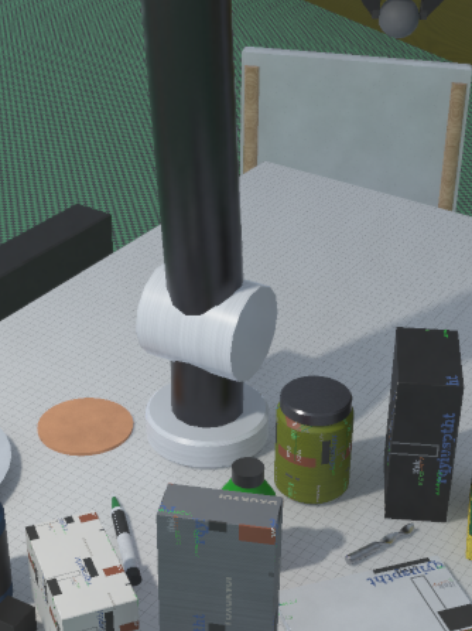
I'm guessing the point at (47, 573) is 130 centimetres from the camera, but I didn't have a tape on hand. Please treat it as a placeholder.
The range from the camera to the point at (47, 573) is 101.6 centimetres.
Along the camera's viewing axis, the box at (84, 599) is 99 centimetres out.
